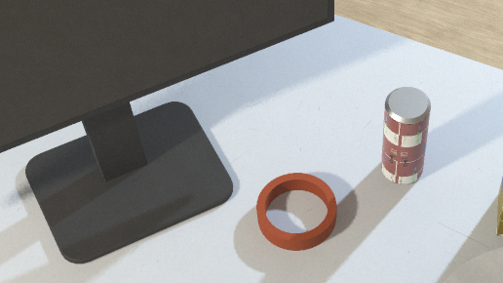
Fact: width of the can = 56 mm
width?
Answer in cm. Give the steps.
Actual size = 5.6 cm (given)
No estimate is needed, so the answer is 5.6 cm.
